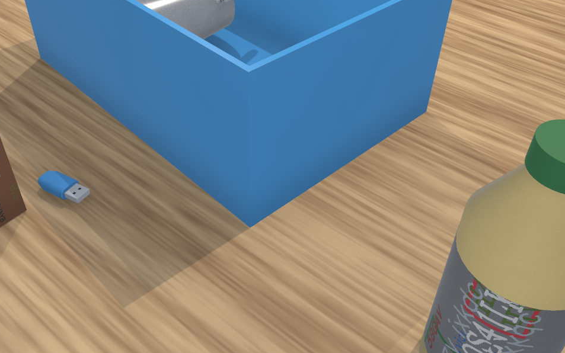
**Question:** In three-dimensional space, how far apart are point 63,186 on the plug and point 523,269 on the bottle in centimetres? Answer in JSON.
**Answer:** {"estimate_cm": 29.9}

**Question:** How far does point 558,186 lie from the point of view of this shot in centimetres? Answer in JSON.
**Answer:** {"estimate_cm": 21.4}

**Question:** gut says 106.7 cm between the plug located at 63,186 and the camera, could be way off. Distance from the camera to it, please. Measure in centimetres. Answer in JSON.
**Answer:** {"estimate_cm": 39.6}

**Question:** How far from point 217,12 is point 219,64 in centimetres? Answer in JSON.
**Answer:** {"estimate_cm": 22.1}

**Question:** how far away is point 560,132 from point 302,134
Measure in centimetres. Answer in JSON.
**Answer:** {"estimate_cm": 17.8}

